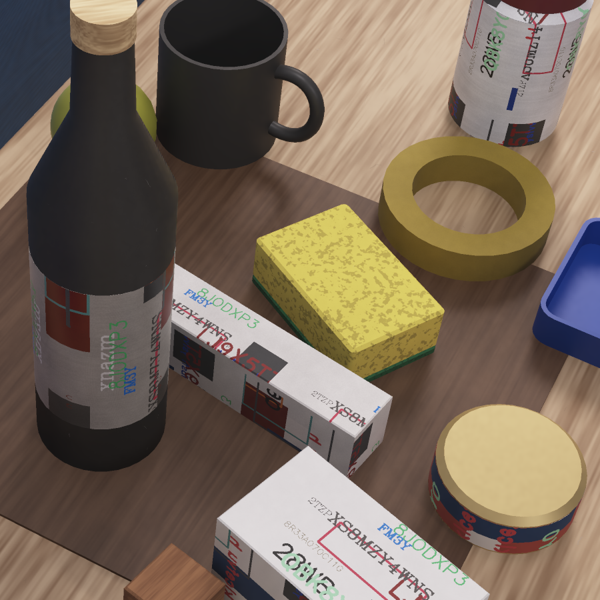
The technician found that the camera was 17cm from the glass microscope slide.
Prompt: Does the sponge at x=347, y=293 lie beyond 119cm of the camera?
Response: nope

